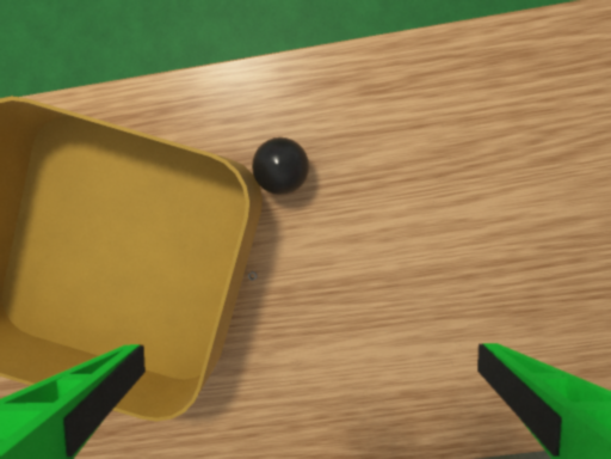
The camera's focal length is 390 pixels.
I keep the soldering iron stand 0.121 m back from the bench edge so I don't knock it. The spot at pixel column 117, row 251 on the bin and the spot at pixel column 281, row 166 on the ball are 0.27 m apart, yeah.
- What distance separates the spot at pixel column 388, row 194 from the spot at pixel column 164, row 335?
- 0.37 m
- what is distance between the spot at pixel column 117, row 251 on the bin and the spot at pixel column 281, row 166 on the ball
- 0.27 m
